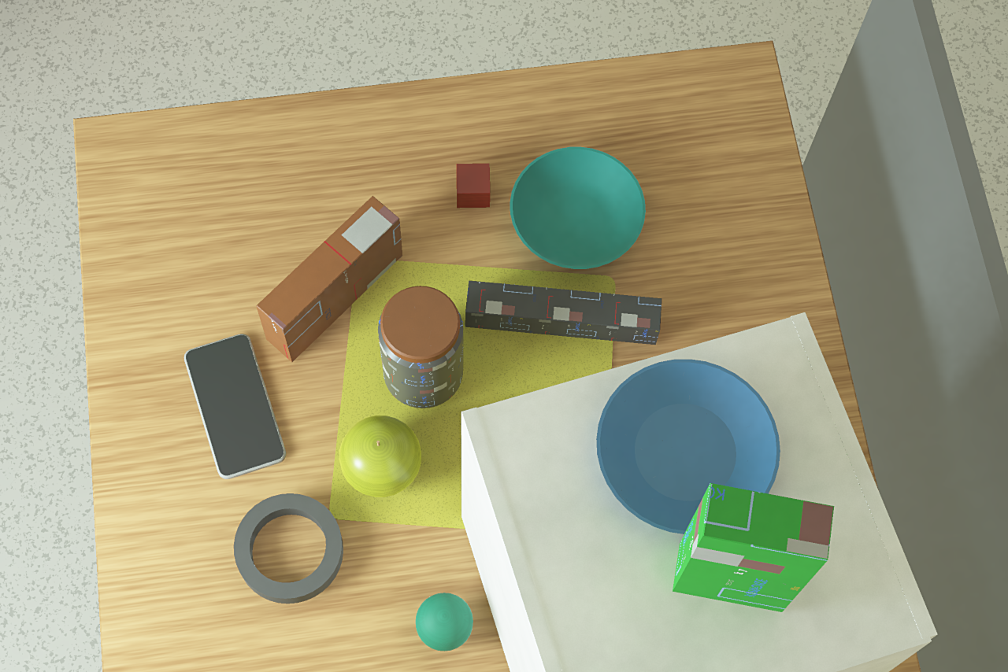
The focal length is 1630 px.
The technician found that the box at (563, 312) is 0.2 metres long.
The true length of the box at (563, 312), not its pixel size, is 0.2 metres.
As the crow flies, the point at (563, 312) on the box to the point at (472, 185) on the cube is 0.2 metres.
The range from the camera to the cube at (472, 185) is 1.7 metres.
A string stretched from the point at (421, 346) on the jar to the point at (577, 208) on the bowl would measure 0.3 metres.
